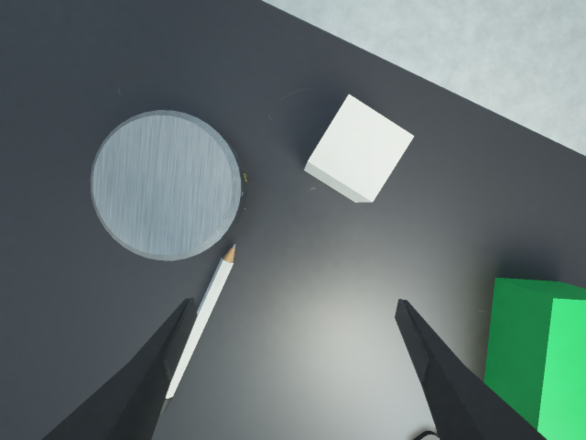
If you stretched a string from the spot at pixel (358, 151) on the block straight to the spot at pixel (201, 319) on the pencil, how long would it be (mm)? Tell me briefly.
It comes to 145 millimetres.
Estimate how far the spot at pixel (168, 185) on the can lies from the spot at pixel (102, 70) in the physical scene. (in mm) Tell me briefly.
102 millimetres or so.
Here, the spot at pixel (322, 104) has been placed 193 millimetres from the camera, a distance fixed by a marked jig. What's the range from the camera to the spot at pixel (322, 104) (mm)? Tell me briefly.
193 millimetres, going by the figure you gave.
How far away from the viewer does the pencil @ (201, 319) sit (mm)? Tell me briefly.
192 millimetres from the camera.
